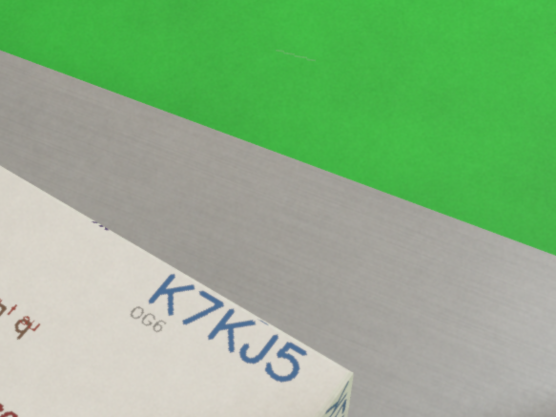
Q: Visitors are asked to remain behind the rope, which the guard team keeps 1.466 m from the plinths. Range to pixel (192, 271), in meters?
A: Roughly 0.233 m from the viewpoint.
